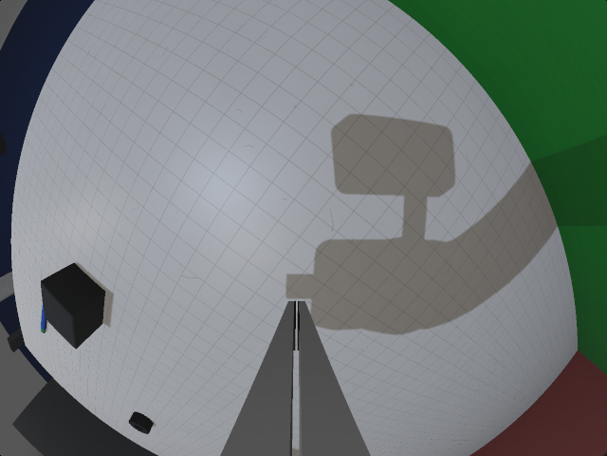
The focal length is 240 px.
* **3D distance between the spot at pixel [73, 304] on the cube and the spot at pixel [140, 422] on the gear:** 225 millimetres
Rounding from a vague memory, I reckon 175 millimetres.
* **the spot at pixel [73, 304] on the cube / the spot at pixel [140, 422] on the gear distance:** 225 millimetres
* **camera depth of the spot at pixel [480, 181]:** 140 millimetres
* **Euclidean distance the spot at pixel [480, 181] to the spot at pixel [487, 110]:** 58 millimetres
